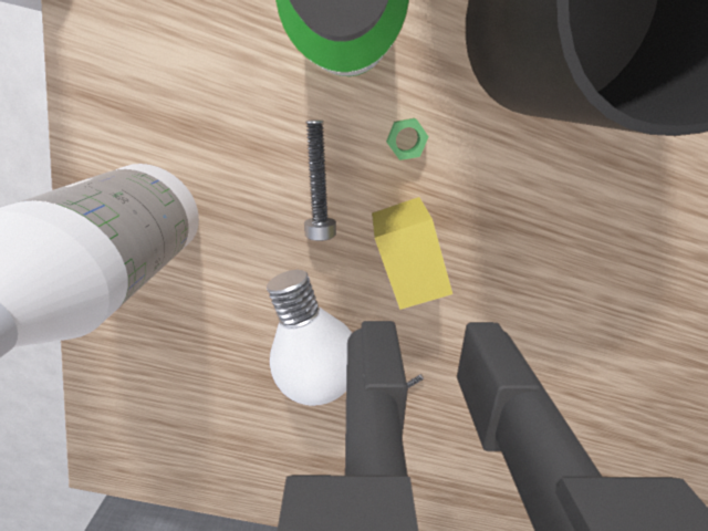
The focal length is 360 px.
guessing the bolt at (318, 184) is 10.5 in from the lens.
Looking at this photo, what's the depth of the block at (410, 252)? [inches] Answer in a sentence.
The range from the camera to the block at (410, 252) is 7.3 in.
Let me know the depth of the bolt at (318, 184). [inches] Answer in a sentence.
The bolt at (318, 184) sits 7.8 in from the camera.
